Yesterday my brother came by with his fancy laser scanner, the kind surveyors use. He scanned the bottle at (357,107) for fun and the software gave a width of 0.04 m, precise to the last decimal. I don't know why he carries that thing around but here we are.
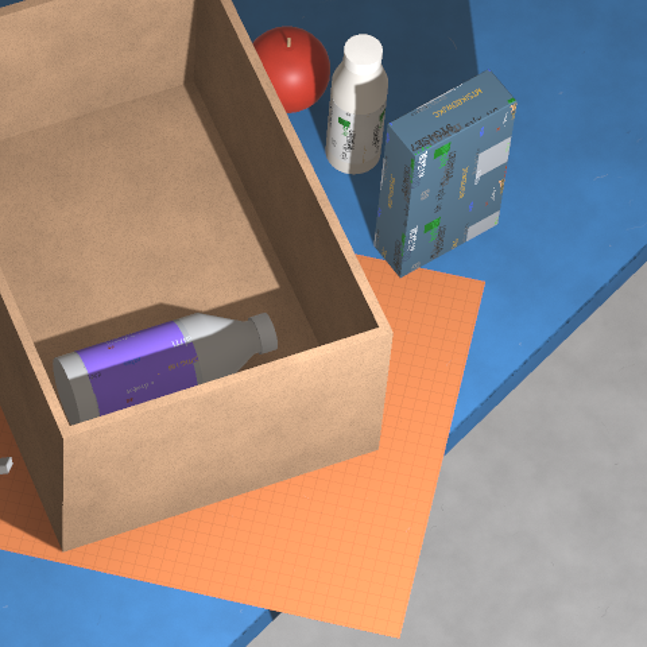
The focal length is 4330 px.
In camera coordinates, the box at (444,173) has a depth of 3.14 m.
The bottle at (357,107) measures 0.04 m across.
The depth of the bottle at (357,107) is 3.21 m.
